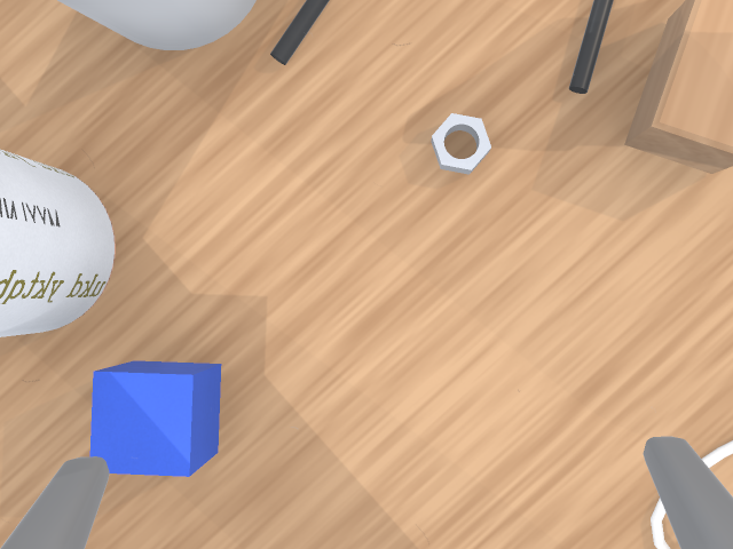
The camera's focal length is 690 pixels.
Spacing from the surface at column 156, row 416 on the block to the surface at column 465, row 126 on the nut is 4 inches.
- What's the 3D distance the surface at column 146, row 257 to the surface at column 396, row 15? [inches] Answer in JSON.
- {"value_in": 4}
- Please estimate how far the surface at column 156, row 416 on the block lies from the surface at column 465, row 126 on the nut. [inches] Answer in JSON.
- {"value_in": 4}
